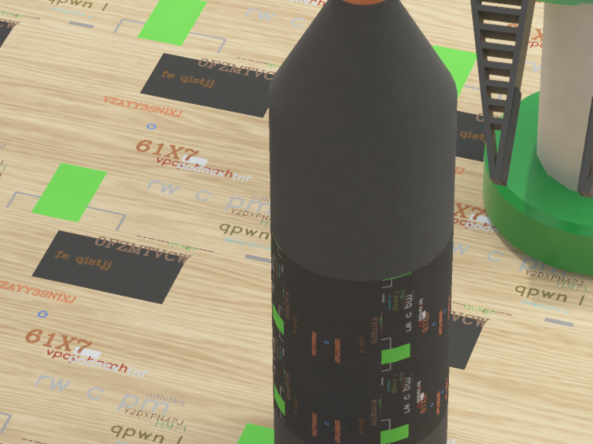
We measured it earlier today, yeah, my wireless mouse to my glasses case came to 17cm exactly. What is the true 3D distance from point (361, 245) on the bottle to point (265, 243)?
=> It comes to 28cm.
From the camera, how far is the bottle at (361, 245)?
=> Depth: 155cm.
